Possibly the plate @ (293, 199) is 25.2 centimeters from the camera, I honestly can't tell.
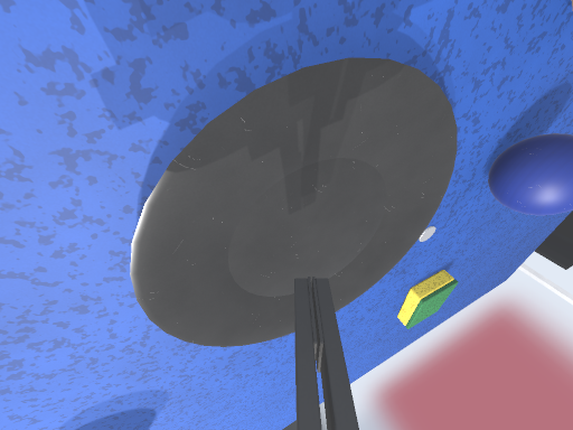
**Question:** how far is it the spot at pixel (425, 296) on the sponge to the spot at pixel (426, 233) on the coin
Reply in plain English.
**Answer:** That's roughly 14.5 centimeters.

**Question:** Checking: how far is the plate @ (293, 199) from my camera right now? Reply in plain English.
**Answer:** Approximately 12.9 centimeters.

